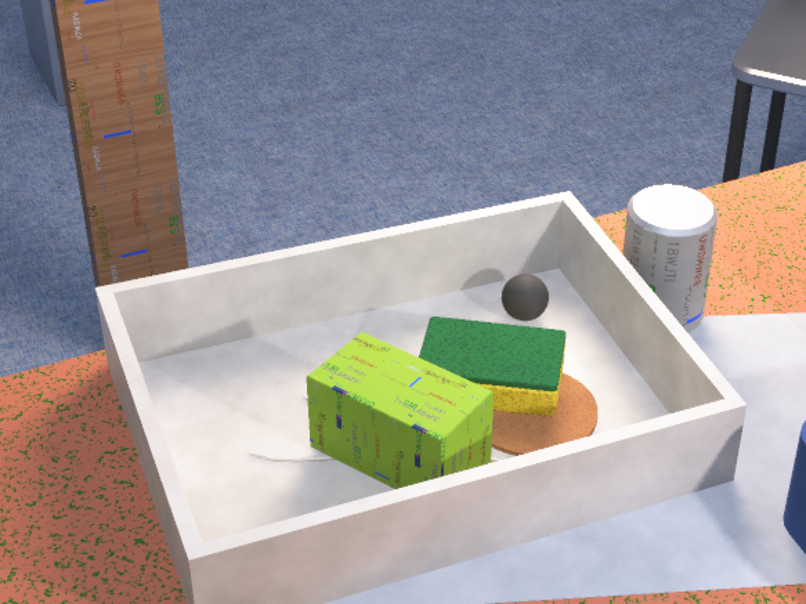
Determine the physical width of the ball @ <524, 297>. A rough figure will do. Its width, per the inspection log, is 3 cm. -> 3 cm
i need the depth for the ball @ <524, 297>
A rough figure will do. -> around 96 cm
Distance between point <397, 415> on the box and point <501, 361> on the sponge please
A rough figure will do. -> around 11 cm
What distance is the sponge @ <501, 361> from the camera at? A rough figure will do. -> around 90 cm
